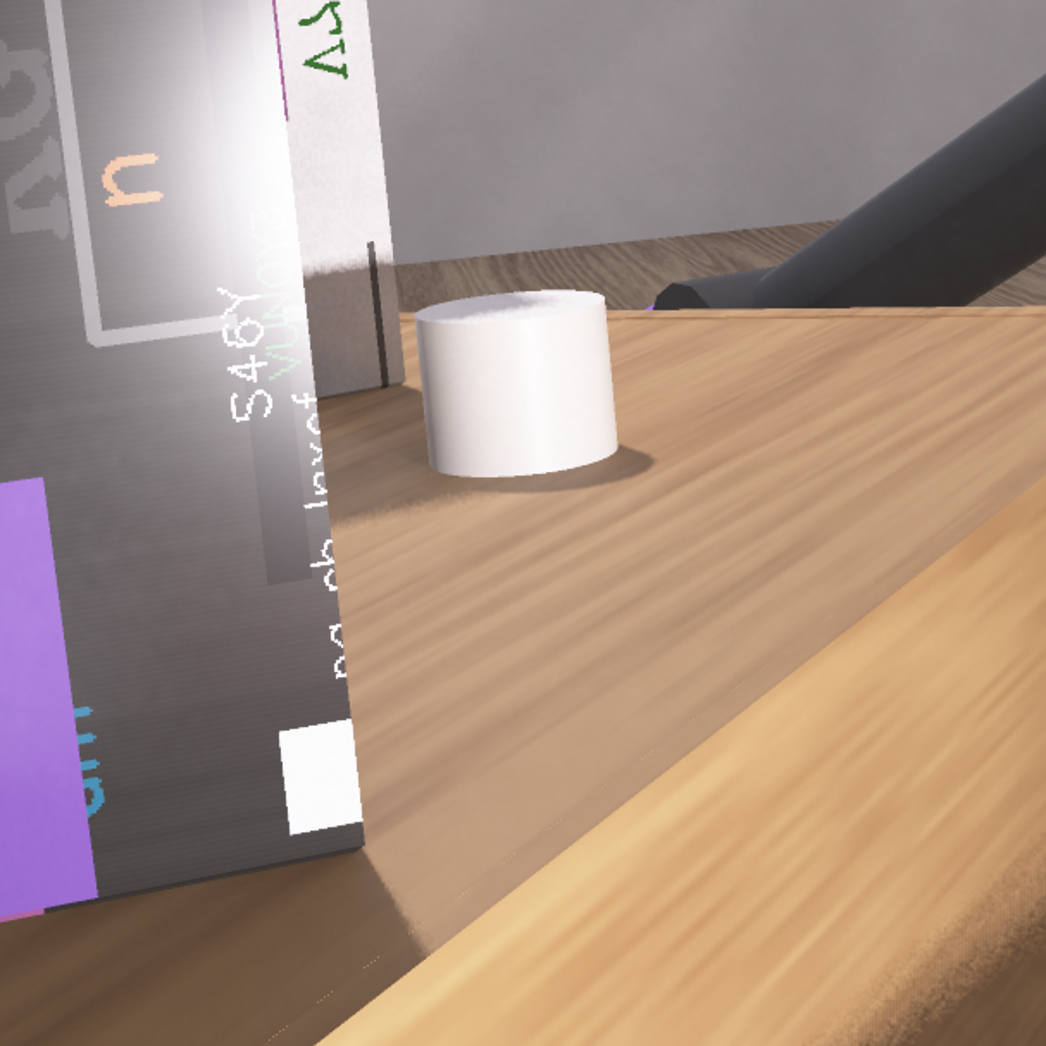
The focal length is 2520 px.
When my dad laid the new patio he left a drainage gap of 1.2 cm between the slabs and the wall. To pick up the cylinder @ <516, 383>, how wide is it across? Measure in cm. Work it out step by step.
Distance from the camera: about 37.9 cm
Endpoints: (423, 393), (610, 374)
Span in the image = sqrt((610 - 423)^2 + (393 - 374)^2) = 188 px
Actual span = distance from the camera * span in the image / focal length = 37.9 * 188 / 2520 = 2.8 cm
